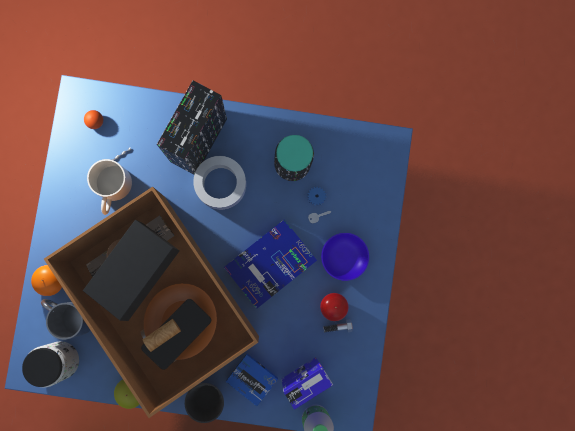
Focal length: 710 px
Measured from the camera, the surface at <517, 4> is 8 feet away.
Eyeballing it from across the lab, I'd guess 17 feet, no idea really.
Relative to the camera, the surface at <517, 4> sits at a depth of 8 feet.
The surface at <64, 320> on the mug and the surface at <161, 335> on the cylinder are 1 foot apart.
